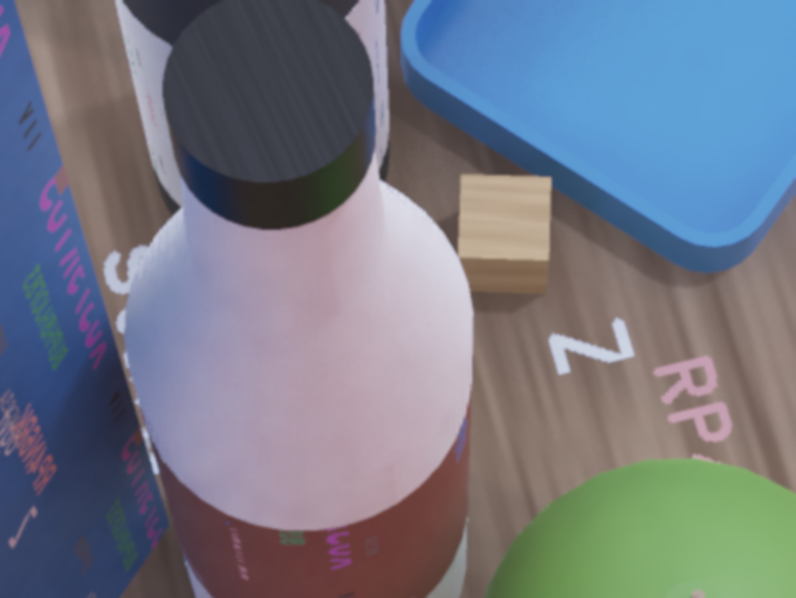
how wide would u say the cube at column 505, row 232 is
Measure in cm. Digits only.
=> 1.9
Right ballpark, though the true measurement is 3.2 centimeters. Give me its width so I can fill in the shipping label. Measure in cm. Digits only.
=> 3.2
